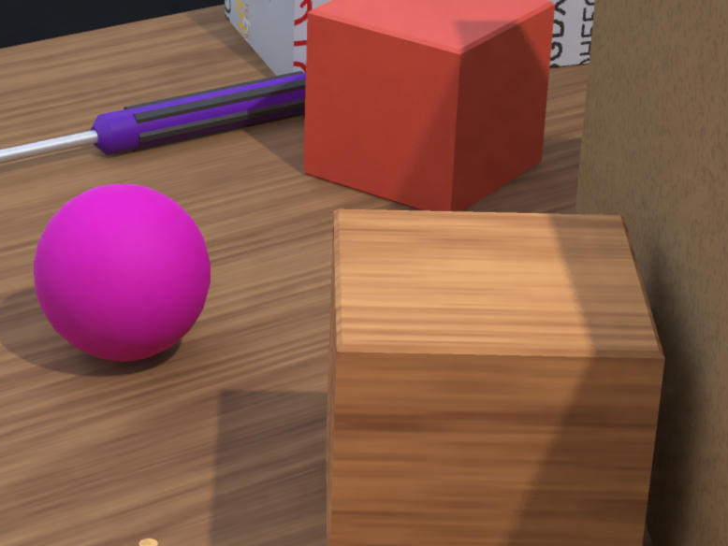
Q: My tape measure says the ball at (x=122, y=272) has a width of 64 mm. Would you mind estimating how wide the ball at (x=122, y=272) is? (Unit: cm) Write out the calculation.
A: Physical size = 6.4 cm (your figure)
So the width is 6.4 cm.
